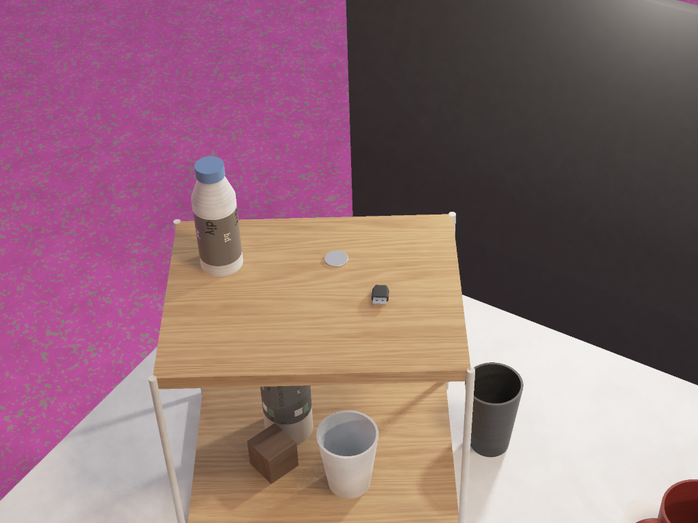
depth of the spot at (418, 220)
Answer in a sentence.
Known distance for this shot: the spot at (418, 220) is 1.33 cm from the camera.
1.33 cm can't be right. It looks like about 1.33 m.
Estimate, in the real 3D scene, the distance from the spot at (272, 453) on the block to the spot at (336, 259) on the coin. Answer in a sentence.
I'd say 0.26 m.
